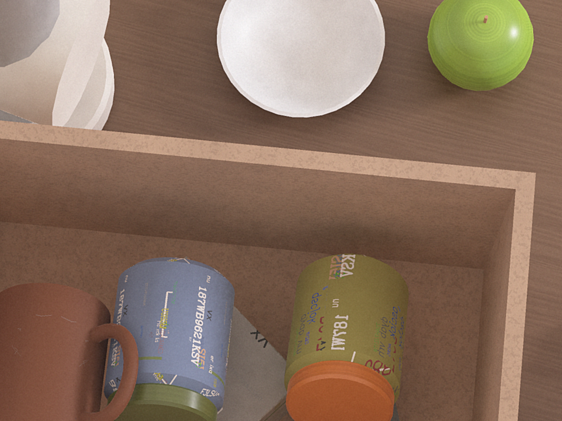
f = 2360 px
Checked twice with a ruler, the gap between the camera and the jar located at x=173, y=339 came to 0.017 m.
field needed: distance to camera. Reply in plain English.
0.017 m can't be right. It looks like about 1.54 m.
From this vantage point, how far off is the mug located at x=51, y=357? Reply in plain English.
1.53 m, roughly.
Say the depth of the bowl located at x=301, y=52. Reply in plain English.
Close to 1.77 m.
